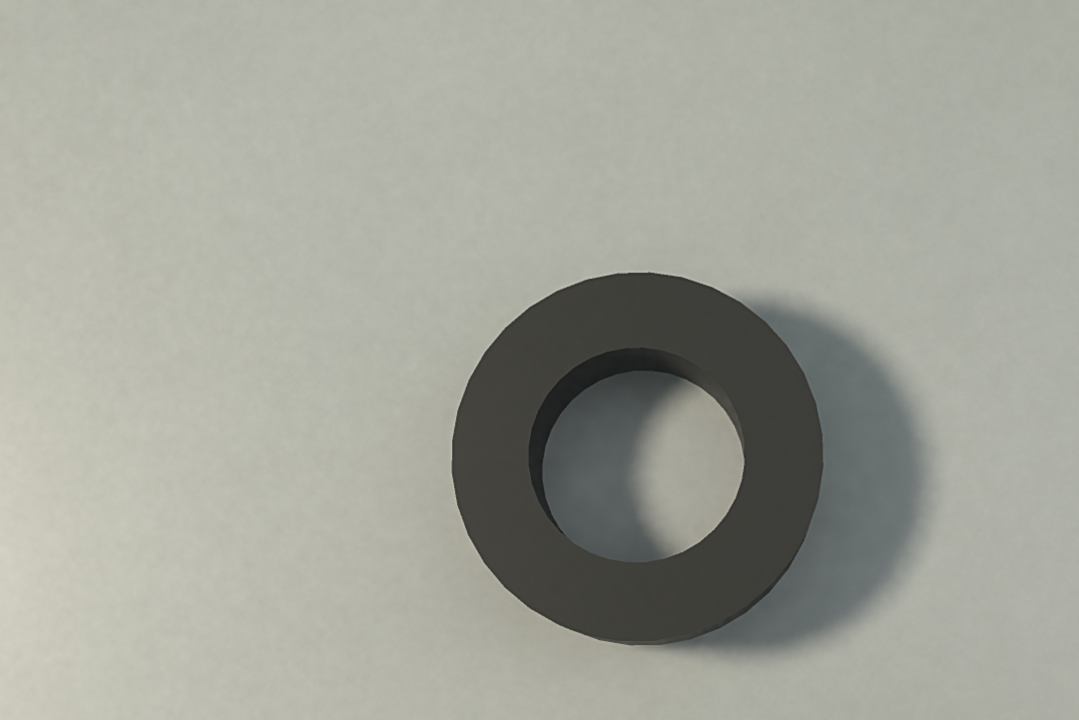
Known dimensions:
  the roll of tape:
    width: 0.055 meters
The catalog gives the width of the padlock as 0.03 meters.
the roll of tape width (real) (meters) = 0.055
